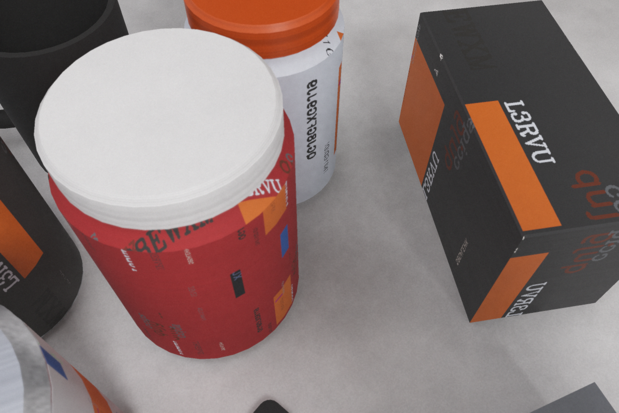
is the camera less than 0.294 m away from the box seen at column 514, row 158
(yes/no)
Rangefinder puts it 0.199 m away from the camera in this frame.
yes

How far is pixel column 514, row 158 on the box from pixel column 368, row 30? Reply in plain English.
0.19 m

